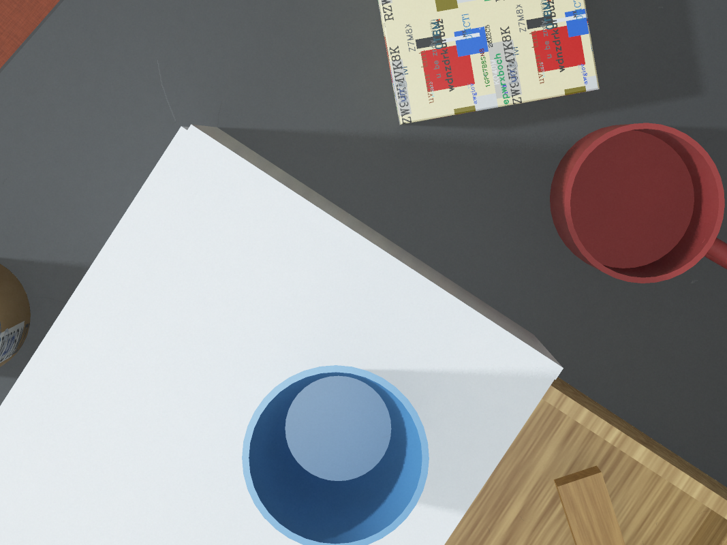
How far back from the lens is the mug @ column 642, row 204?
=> approximately 40.5 inches
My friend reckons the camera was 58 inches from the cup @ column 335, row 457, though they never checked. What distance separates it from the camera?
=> approximately 34.7 inches
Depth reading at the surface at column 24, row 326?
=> approximately 40 inches
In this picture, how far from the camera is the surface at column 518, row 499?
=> approximately 40.7 inches
